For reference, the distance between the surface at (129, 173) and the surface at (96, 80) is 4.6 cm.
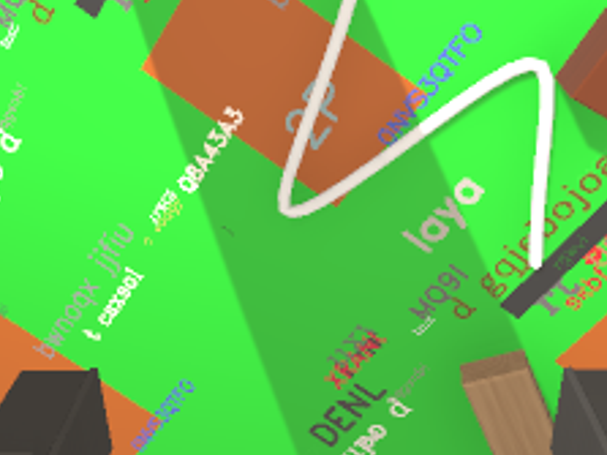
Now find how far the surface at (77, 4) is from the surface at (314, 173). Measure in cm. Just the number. 12.7
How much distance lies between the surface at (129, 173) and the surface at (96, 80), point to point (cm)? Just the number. 4.6
